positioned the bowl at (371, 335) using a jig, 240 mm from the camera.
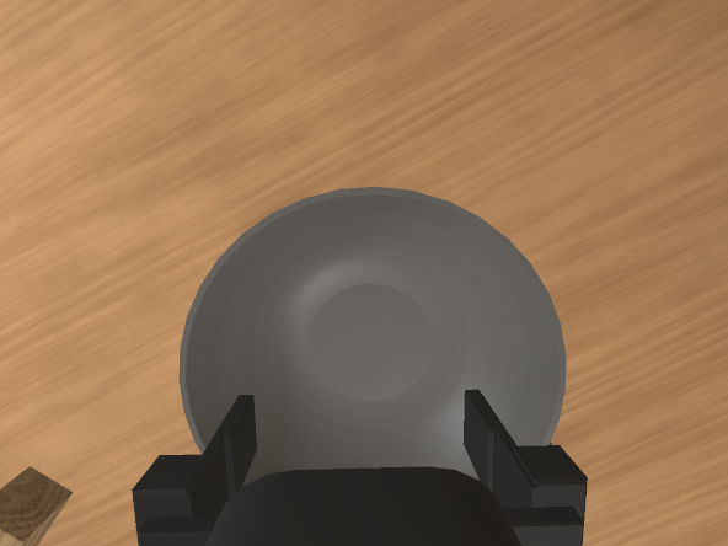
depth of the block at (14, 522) That's 230 mm.
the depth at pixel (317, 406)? The depth is 244 mm.
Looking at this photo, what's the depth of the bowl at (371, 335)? That's 240 mm.
